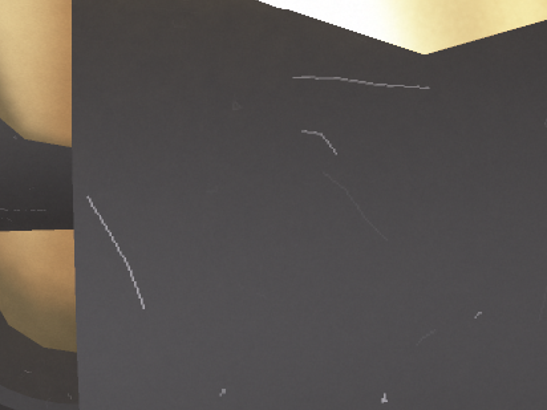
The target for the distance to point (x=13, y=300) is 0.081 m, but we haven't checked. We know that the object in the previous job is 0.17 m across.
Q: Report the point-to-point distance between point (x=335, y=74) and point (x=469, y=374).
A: Approximately 0.034 m.
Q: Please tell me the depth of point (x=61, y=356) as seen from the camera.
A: Roughly 0.939 m from the viewpoint.
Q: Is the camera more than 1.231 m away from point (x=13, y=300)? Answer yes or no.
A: No.
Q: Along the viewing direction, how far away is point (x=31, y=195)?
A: Roughly 0.844 m.
